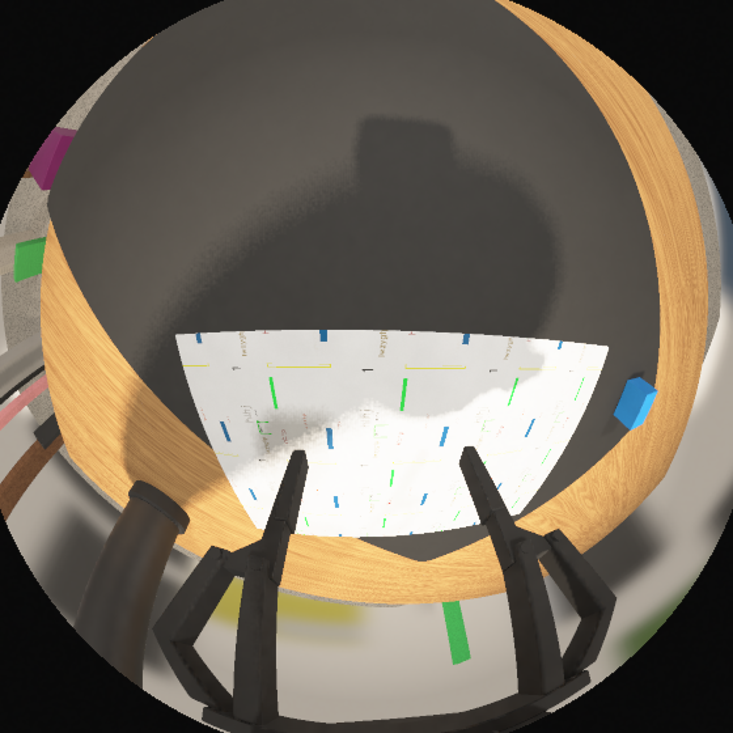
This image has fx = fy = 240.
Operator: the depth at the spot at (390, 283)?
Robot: Its depth is about 10.5 cm.
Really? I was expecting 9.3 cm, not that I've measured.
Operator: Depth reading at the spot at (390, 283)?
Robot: About 10.5 cm from the camera.
